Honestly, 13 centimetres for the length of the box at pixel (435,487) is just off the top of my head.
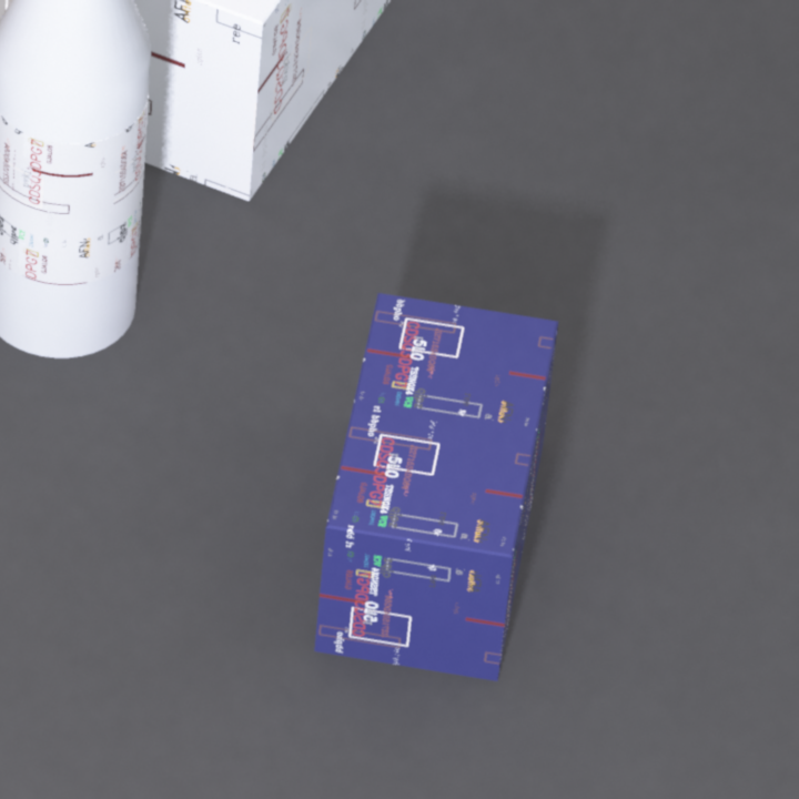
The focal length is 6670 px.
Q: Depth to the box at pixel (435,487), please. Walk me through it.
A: True size ≈ 14.1 cm
Edge pixels: (400, 665), (468, 307)
Size in the image = √((468 − 400)² + (665 − 307)²) = 364 px
Distance from the camera = focal length × true size / size in the image = 6670 × 14.1 / 364 = 258.4 cm
